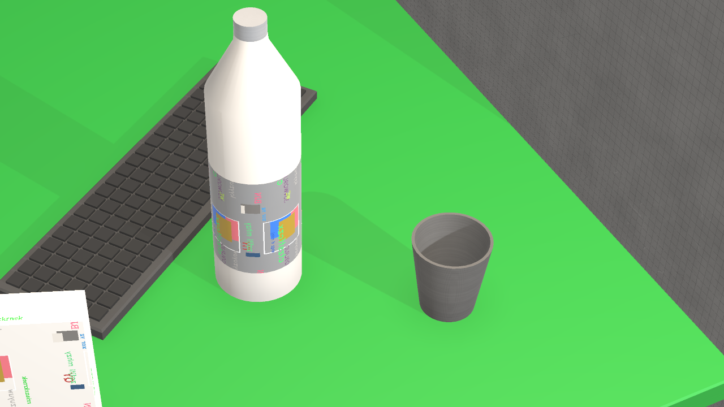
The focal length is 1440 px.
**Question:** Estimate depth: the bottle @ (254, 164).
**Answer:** 4.3ft

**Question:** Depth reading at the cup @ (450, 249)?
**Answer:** 4.7ft

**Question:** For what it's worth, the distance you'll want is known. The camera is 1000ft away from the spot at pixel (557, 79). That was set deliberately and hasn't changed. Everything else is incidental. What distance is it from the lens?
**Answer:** I think there's been a mix-up: it looks like 5.7ft, not 1000ft.

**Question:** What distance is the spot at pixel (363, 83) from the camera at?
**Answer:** 5.6ft

